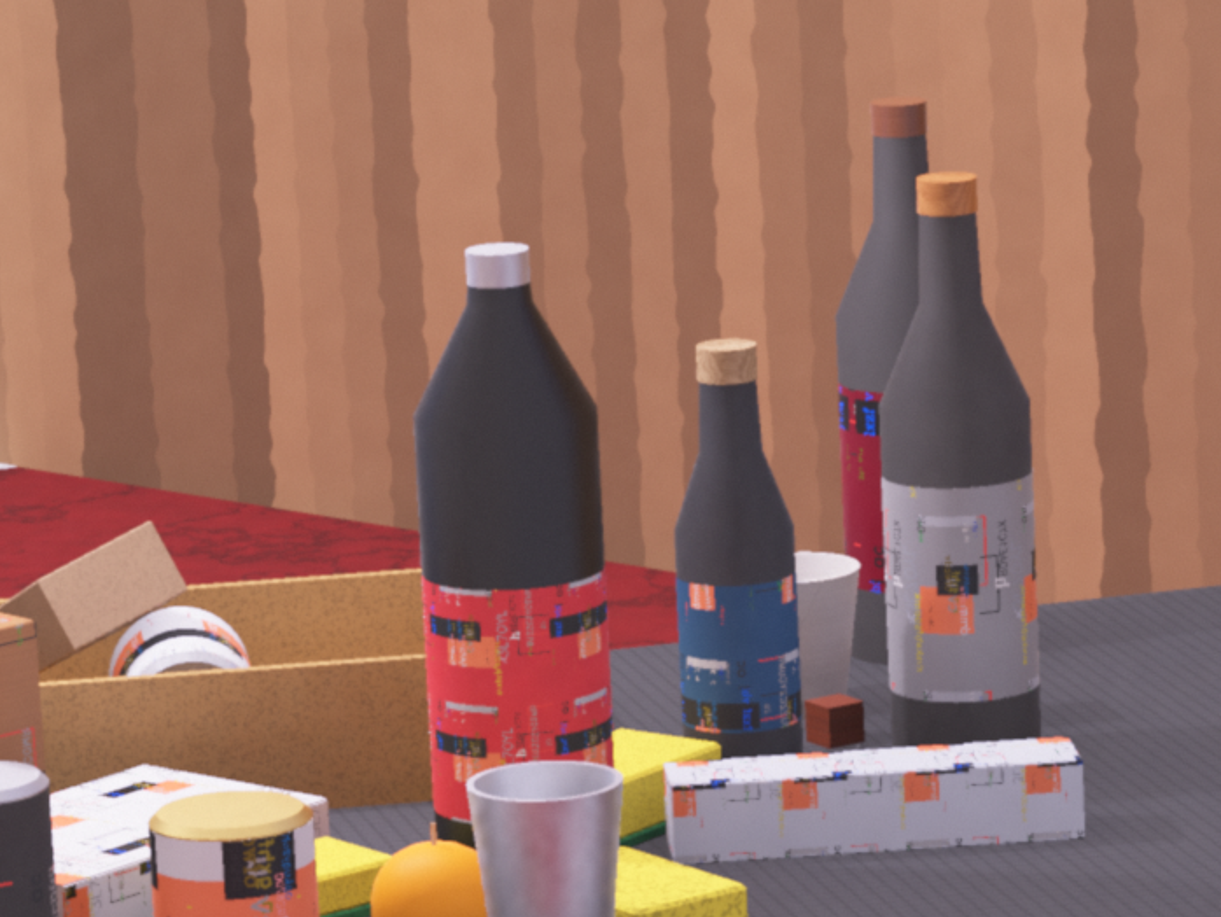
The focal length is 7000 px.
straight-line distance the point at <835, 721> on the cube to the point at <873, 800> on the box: 0.21 meters
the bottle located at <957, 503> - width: 0.07 meters
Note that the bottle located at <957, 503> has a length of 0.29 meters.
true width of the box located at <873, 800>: 0.05 meters
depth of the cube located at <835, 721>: 3.63 meters
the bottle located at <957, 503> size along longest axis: 0.29 meters
